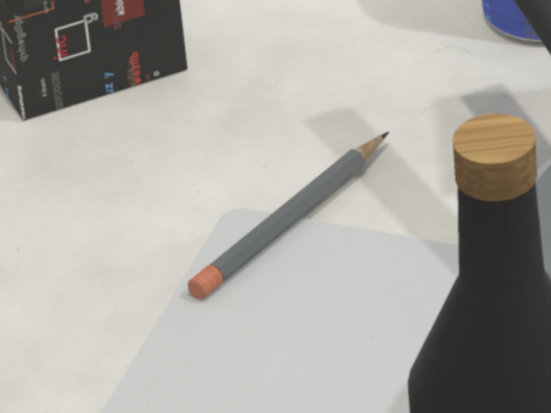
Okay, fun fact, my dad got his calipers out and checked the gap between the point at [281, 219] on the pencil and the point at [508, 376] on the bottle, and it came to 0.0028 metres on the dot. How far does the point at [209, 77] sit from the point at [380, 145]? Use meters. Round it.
My estimate is 0.1 metres.

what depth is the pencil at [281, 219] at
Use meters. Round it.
The camera is 1.9 metres from the pencil at [281, 219].

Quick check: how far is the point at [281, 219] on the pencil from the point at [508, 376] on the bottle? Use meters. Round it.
I think there's been a mix-up: it looks like 0.4 metres, not 0.0028 metres.

